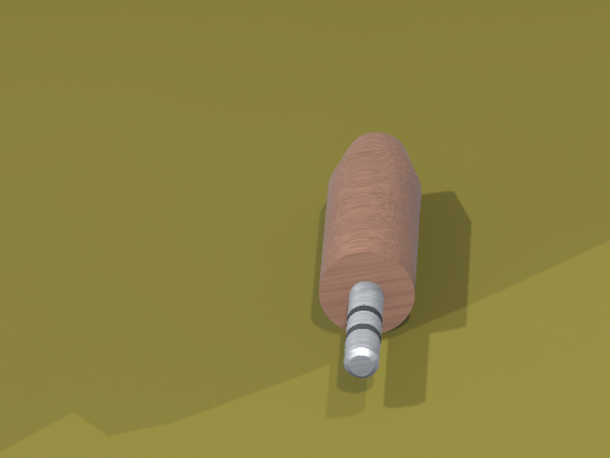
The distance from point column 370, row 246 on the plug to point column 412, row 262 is 0.5 cm.
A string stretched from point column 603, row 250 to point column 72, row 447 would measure 5.8 cm.
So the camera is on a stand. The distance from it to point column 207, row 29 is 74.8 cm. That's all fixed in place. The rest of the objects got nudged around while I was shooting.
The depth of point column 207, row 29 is 74.8 cm.
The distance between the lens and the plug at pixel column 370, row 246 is 67.8 cm.
